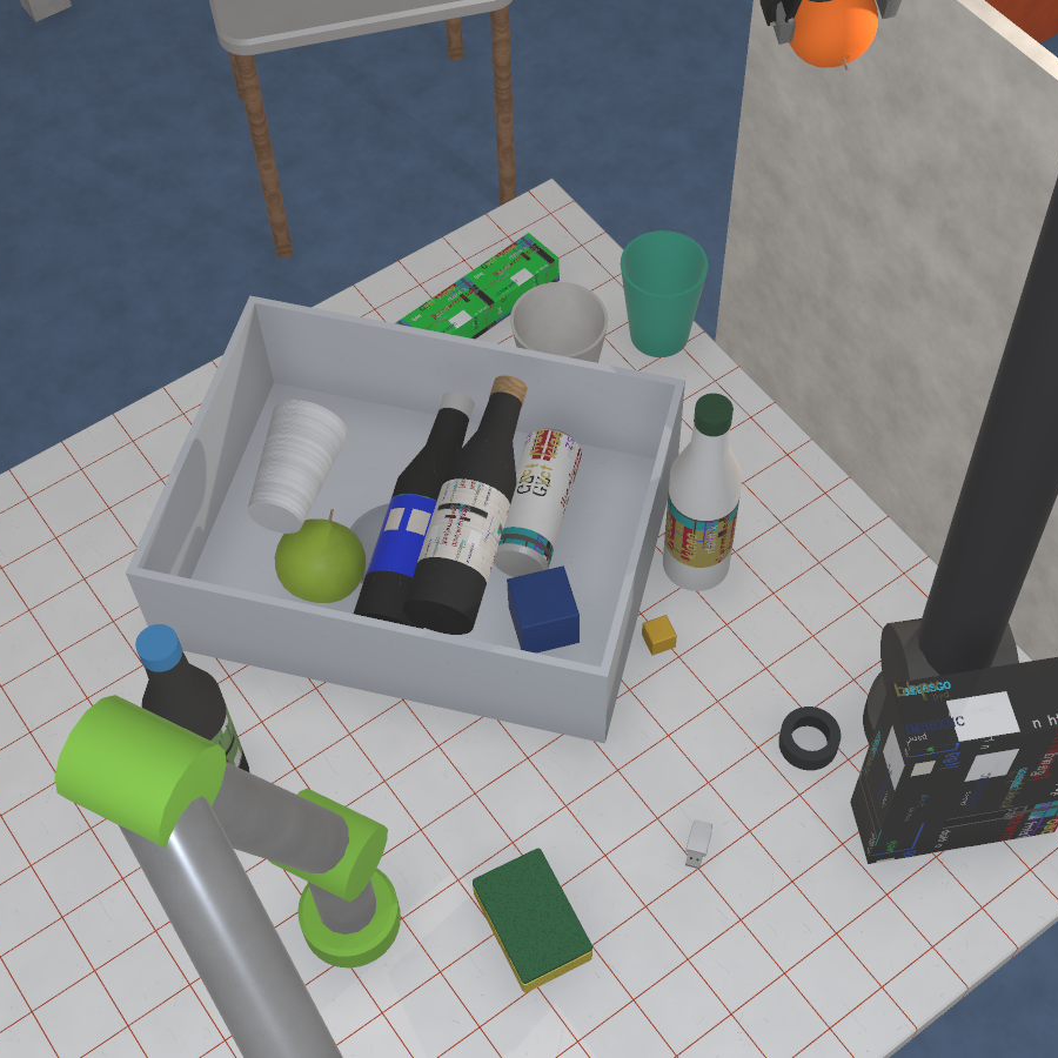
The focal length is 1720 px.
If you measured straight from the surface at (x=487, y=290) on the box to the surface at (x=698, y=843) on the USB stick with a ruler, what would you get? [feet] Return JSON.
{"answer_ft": 1.9}
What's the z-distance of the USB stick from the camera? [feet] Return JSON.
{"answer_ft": 4.6}
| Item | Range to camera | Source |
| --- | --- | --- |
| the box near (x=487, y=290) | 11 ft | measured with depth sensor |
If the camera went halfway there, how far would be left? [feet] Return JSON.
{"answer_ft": 5.5}
